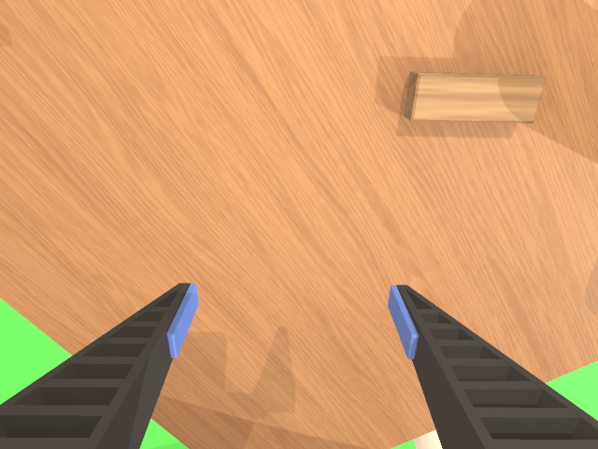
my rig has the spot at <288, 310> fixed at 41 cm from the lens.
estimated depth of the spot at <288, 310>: 41 cm
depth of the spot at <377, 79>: 31 cm
